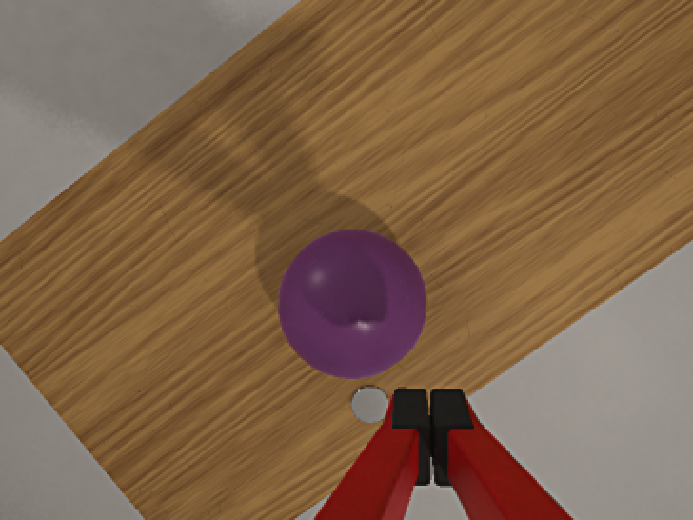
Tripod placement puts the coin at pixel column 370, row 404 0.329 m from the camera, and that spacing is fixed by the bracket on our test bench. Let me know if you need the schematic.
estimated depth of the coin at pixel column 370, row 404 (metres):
0.329
